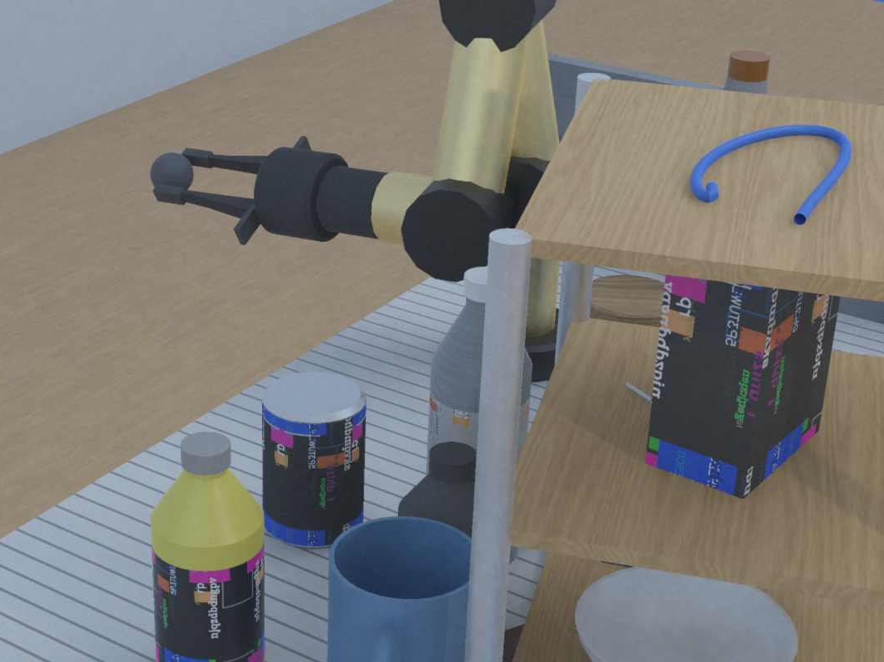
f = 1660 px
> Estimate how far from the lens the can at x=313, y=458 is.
45.6 in
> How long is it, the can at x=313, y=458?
5 in
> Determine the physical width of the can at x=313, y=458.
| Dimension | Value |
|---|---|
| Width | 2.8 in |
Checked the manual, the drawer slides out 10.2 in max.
2.8 in
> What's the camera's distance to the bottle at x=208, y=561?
38.3 in
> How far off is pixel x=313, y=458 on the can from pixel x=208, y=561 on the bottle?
7.2 in
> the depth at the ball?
58.2 in
